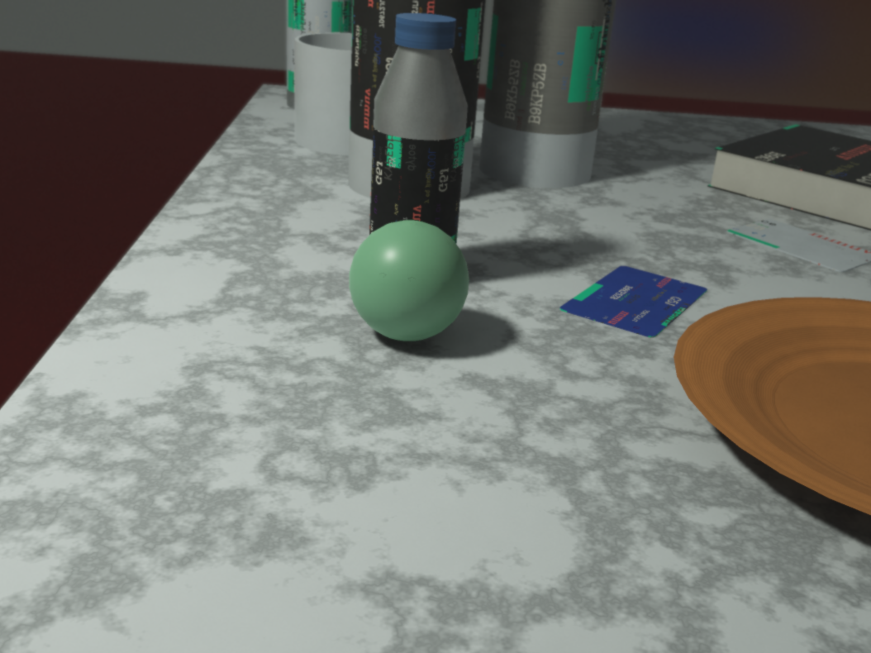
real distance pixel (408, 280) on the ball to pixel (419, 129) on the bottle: 3.8 inches
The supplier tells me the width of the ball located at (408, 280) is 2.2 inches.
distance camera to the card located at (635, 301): 20.9 inches
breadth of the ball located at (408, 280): 2.2 inches
